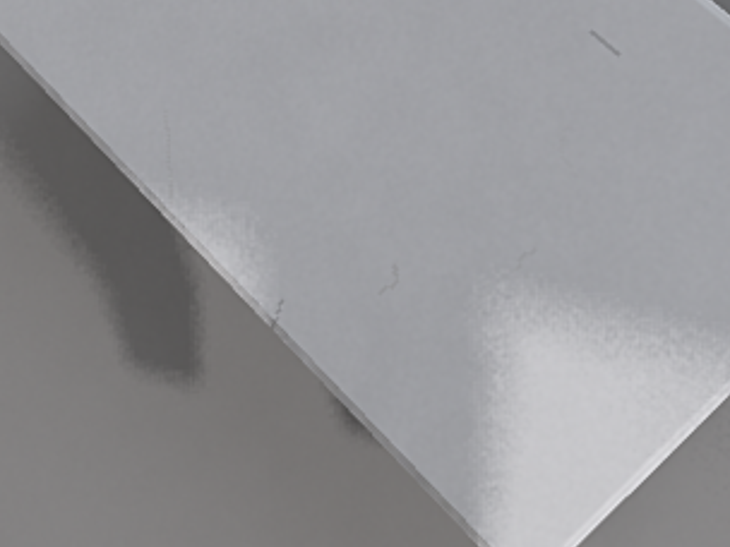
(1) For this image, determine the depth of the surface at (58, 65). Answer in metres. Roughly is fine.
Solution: 0.12
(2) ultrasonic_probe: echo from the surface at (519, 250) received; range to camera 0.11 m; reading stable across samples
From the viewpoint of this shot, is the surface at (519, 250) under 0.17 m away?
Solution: yes
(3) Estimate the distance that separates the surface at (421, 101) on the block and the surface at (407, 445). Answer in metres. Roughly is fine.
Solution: 0.03
